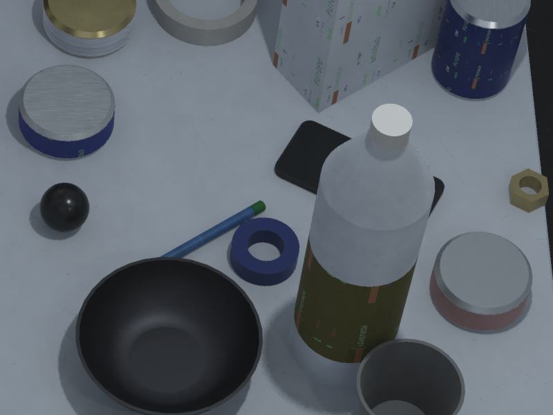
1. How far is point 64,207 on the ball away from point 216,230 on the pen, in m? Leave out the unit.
0.14
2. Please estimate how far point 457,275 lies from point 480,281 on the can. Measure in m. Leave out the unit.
0.02
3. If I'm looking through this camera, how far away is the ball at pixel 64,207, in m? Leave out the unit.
1.84
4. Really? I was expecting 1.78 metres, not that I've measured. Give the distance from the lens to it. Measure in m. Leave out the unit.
1.84
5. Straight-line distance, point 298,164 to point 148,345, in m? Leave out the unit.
0.23
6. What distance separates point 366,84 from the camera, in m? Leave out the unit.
2
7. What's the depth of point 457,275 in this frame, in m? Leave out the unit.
1.85
